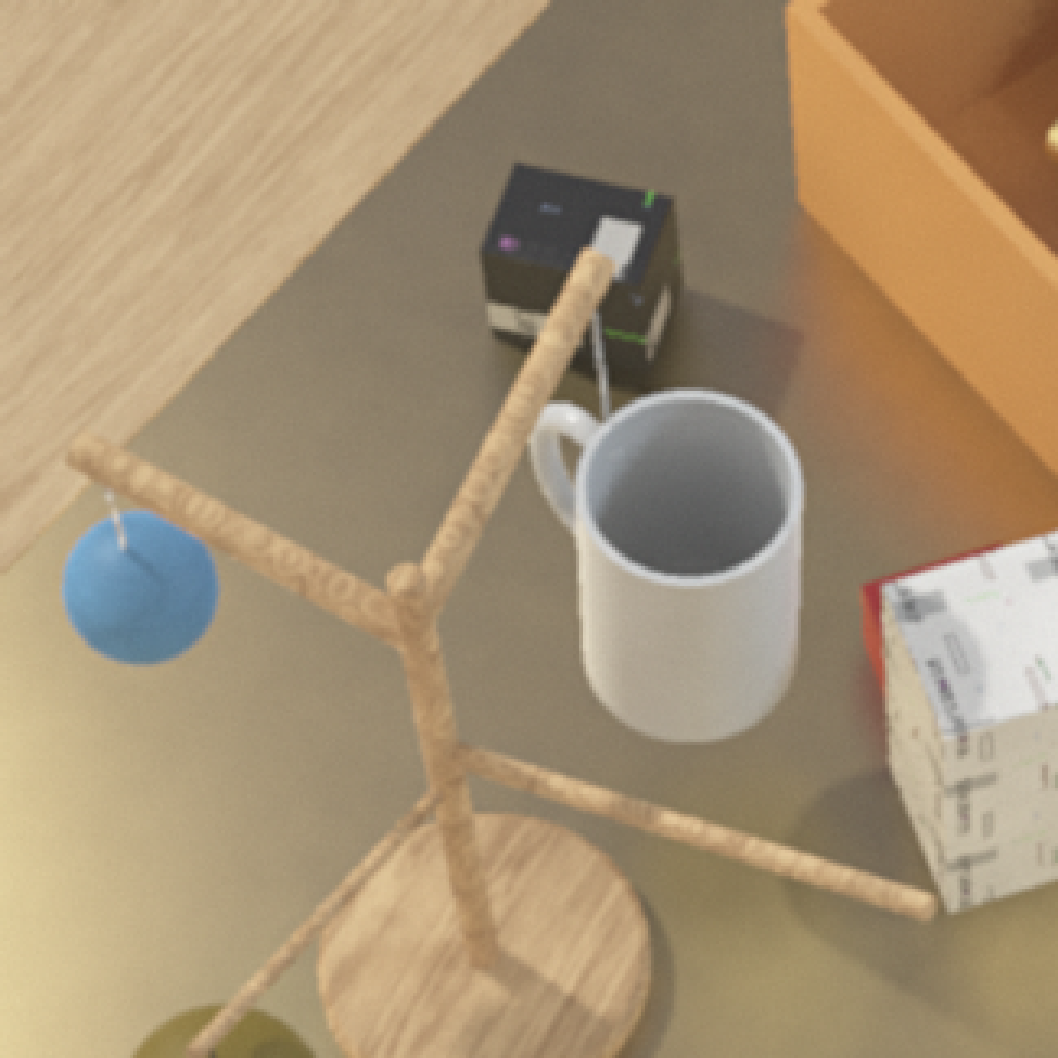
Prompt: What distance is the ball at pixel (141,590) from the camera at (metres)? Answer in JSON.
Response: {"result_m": 1.59}

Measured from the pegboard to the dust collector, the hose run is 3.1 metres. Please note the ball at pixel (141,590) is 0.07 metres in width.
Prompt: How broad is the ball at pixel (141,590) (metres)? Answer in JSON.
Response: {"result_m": 0.07}

